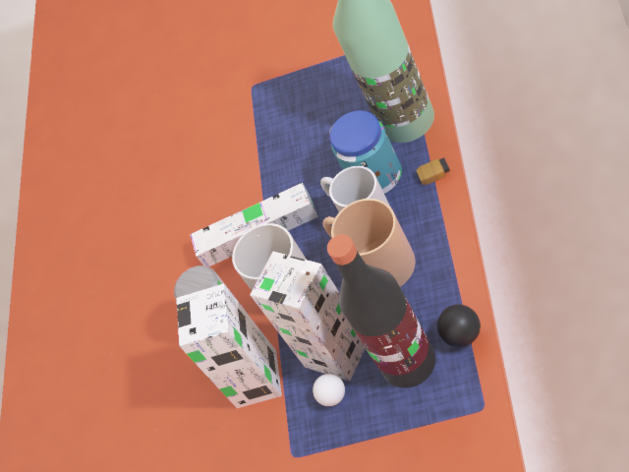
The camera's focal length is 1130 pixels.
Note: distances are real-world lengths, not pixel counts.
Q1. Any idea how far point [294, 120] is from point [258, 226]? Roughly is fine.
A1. Measured point to point, point [294, 120] and point [258, 226] are 30 centimetres apart.

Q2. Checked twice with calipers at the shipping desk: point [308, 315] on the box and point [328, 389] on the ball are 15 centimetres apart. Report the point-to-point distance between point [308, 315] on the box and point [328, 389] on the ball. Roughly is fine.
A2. The Euclidean distance from point [308, 315] on the box to point [328, 389] on the ball measures 15 centimetres.

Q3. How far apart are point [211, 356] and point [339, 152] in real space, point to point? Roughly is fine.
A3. Measured in 3D, the distance from point [211, 356] to point [339, 152] is 37 centimetres.

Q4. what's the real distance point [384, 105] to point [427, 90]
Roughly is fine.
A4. Measured in 3D, the distance from point [384, 105] to point [427, 90] is 14 centimetres.

